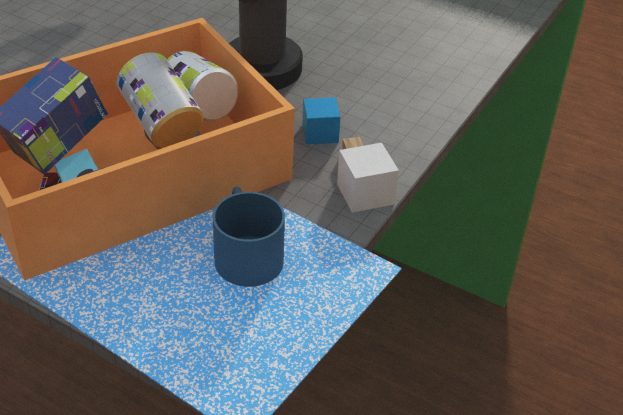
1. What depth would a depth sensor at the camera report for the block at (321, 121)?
50.5 inches.
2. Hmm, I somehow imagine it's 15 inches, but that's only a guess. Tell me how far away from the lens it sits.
50.5 inches.
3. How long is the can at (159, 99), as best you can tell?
4.9 inches.
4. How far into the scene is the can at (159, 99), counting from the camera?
44.6 inches.
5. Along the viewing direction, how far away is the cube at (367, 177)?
45.8 inches.
